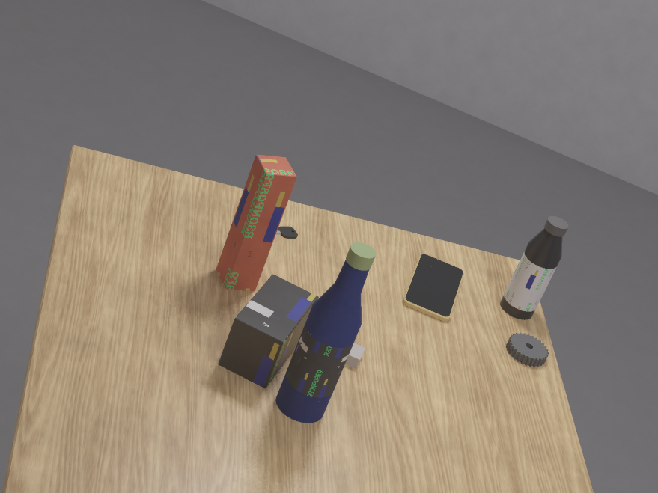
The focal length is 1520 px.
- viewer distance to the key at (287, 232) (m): 2.11
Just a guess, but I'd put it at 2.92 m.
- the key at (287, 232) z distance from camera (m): 2.11
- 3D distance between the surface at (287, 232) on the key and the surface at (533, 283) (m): 0.35
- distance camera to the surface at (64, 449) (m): 1.6
